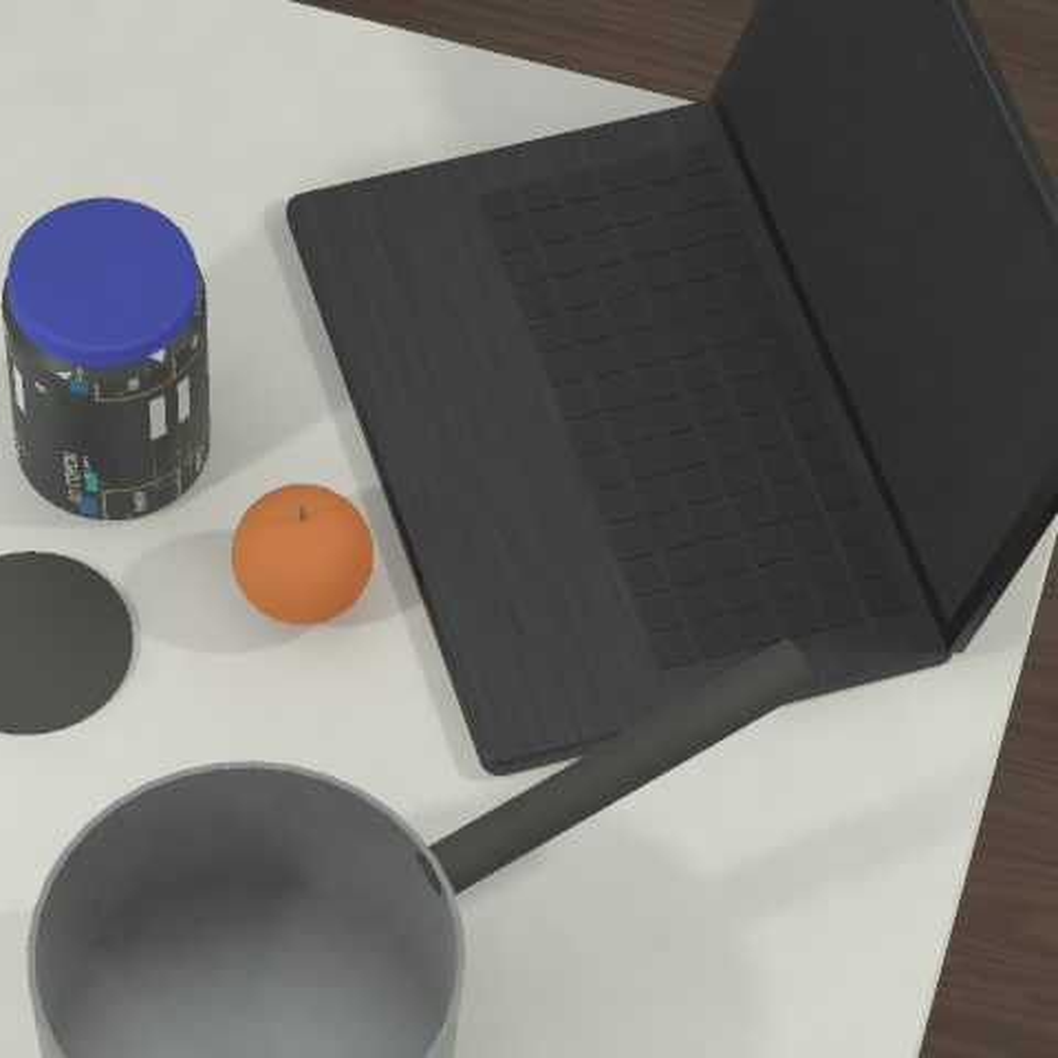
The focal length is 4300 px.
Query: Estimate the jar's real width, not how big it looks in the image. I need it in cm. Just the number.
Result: 8
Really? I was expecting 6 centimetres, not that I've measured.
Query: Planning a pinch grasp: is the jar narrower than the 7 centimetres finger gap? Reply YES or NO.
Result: NO.
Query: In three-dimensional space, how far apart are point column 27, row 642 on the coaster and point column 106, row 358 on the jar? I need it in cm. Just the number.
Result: 14
